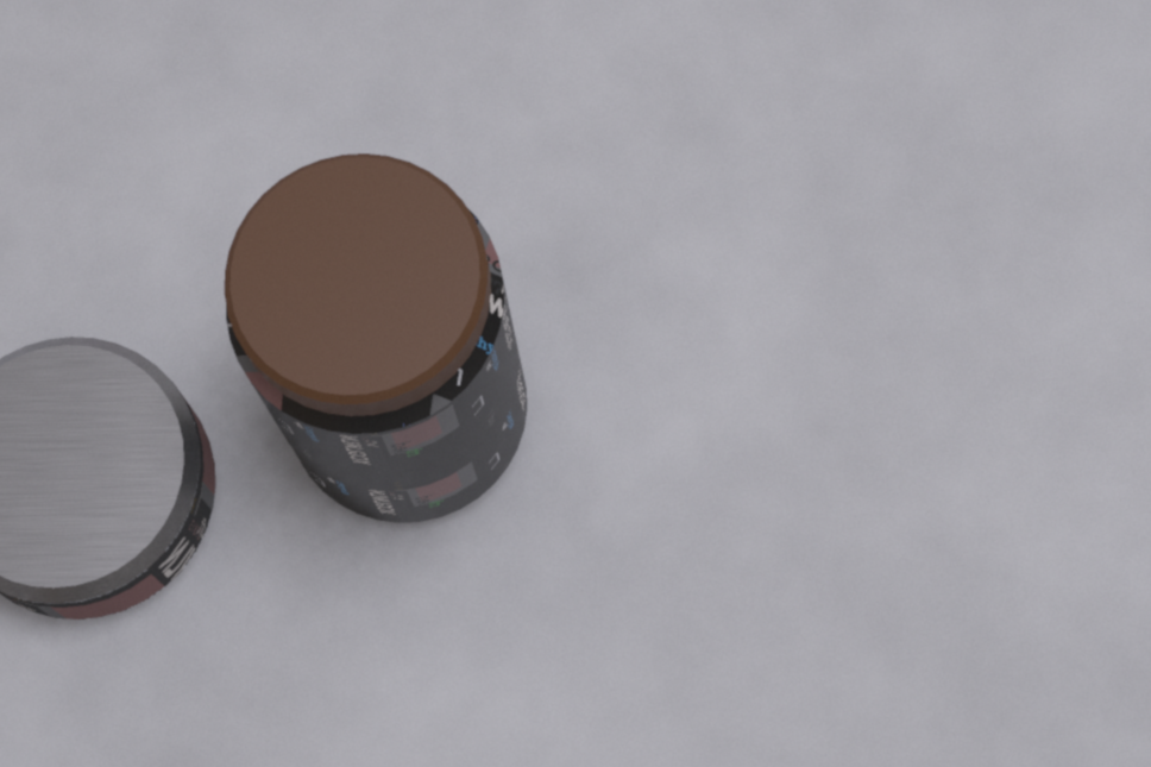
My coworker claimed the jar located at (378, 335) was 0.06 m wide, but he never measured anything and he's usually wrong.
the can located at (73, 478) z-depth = 0.681 m
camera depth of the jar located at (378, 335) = 0.584 m
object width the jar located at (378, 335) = 0.074 m
